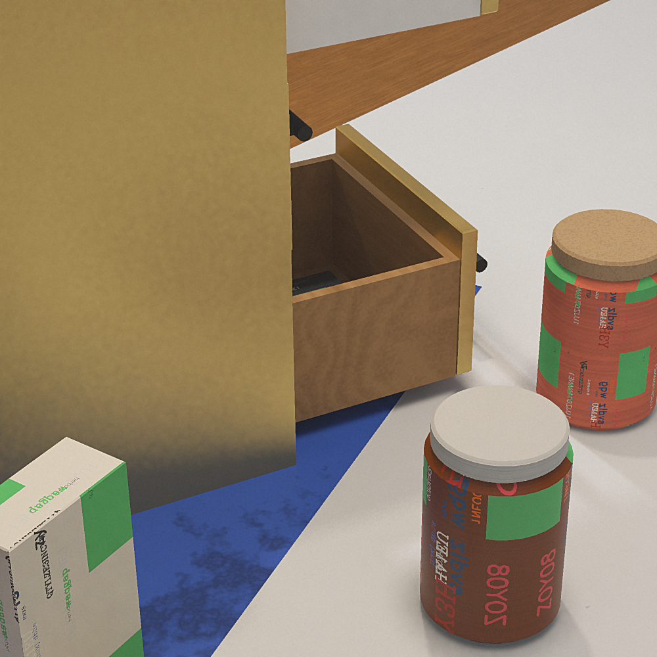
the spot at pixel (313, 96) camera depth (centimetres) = 333.7
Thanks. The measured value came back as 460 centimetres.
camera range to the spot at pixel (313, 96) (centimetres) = 460
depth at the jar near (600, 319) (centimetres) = 149.2
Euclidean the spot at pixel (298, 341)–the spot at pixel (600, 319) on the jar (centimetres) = 27.7
